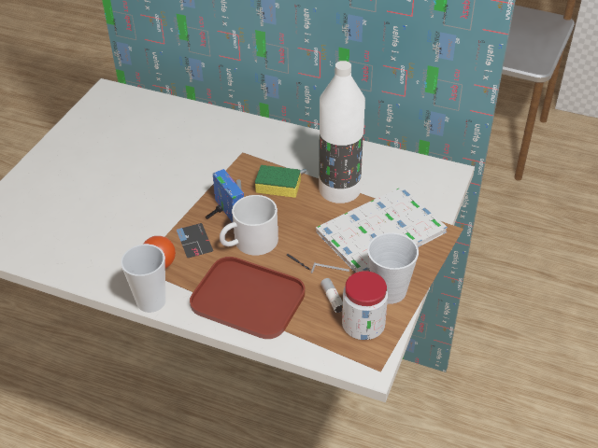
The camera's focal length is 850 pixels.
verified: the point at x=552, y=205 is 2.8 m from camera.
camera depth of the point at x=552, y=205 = 2.8 m
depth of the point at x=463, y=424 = 2.2 m
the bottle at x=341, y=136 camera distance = 1.5 m
